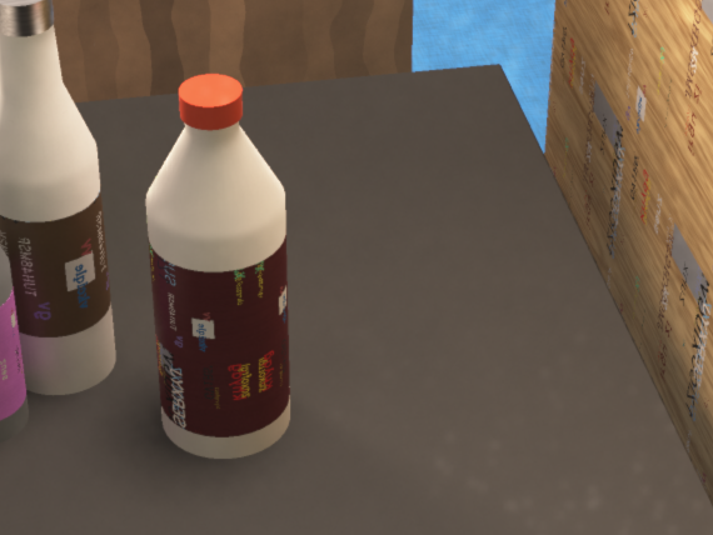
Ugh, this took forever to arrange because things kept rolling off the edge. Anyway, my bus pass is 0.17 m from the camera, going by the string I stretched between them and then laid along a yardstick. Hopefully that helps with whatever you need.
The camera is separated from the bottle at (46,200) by 0.97 m.
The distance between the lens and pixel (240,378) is 0.97 m.
